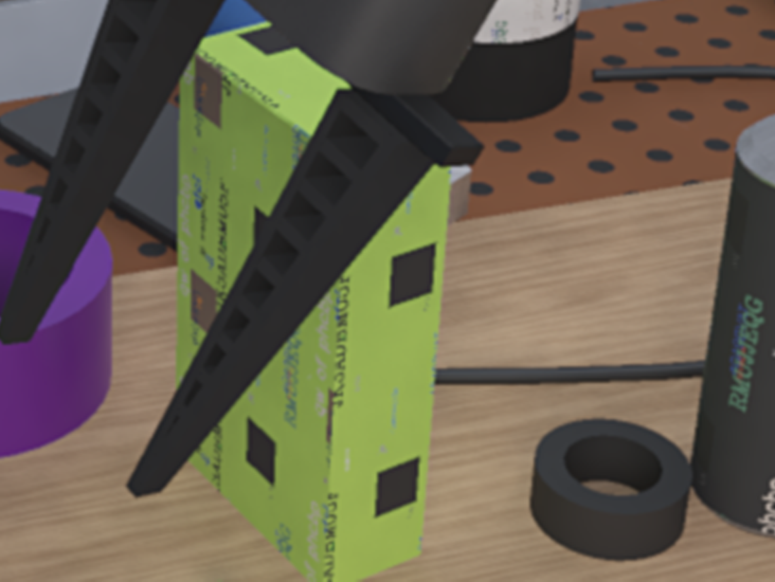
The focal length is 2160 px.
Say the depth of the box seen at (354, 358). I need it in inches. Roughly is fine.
The box seen at (354, 358) sits about 25 inches away.
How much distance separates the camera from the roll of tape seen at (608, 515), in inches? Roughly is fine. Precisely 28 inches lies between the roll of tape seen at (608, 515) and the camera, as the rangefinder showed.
That's 28 inches.
